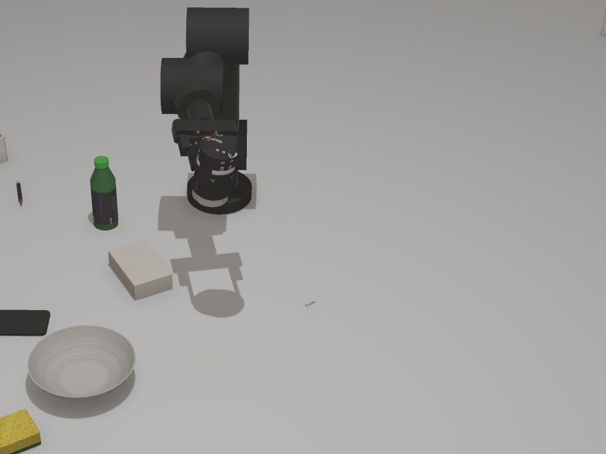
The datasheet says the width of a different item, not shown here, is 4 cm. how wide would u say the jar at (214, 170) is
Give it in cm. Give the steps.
Depth: about 195.1 cm
Opposite edges: (195, 166), (233, 174)
Apparent size = sqrt((233 - 195)^2 + (174 - 166)^2) = 39 px
Focal length: about 1120 px
Actual size = depth * apparent size / focal length = 195.1 * 39 / 1120 = 6.8 cm
